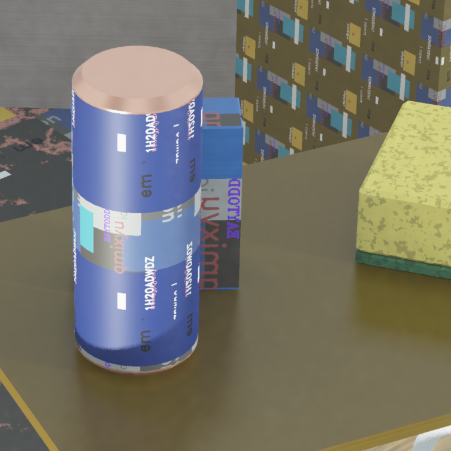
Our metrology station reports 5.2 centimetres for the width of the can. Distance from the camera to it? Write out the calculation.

Physical size ≈ 5.2 cm, as given
Edge pixels: (73, 210), (200, 210)
Size in pixels = 200 − 73 = 127 px
Focal length ≈ 2480 px
Depth = focal length × physical size / size in pixels = 2480 × 5.2 / 127 = 101.5 cm
